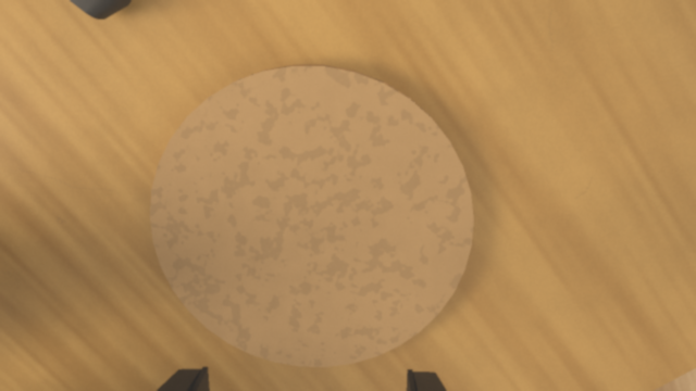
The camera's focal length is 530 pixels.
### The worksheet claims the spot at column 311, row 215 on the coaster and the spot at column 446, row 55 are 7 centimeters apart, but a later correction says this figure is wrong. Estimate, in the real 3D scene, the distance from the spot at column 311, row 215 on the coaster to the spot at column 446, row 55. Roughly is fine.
Around 5 centimeters, point to point.

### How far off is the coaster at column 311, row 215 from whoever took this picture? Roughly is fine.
Close to 14 centimeters.

